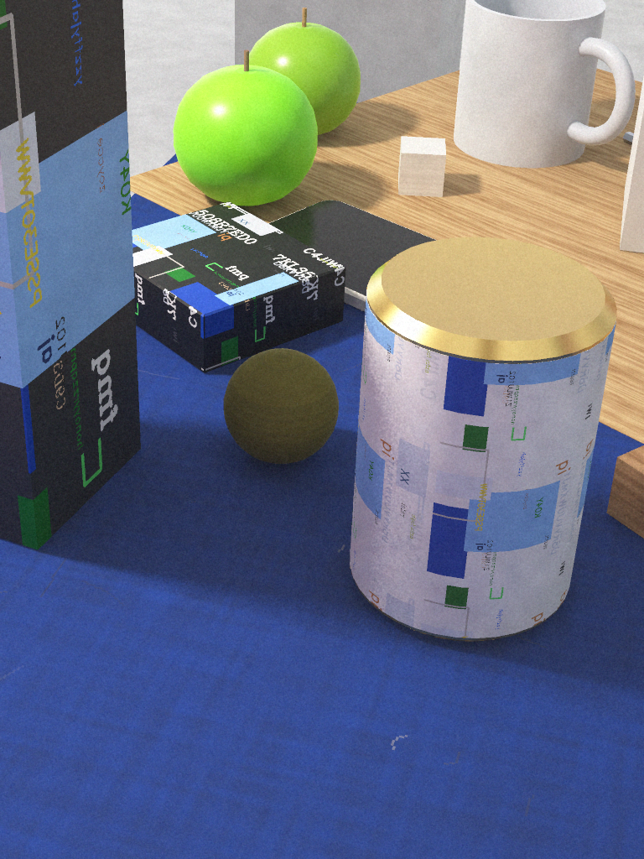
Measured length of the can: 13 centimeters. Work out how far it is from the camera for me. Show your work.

Physical span = 13.0 cm (from the question)
Endpoints: (469, 641), (495, 238)
Span in pixels = √((495 - 469)² + (641 - 238)²) = 404 px
Focal length ≈ 1380 px
Distance = focal length × physical span / span in pixels = 1380 × 13.0 / 404 = 44.4 cm
